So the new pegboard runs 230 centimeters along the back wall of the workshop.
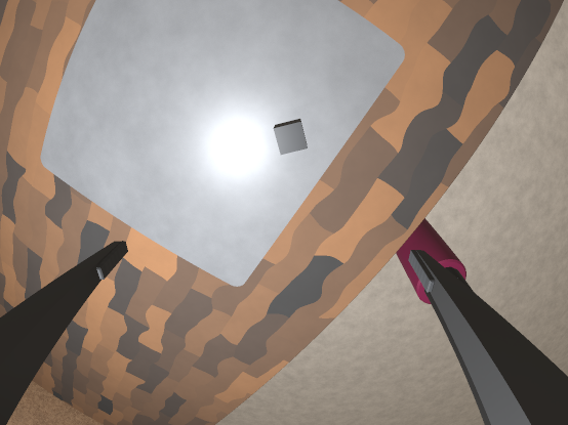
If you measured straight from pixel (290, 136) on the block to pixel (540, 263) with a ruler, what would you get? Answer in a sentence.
Pixel (290, 136) on the block and pixel (540, 263) are 174.5 centimeters apart.

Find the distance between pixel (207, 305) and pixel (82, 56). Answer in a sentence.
A straight line from pixel (207, 305) to pixel (82, 56) would be 43.6 centimeters long.

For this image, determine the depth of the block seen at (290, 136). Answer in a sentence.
Relative to the camera, the block seen at (290, 136) sits at a depth of 34.3 centimeters.

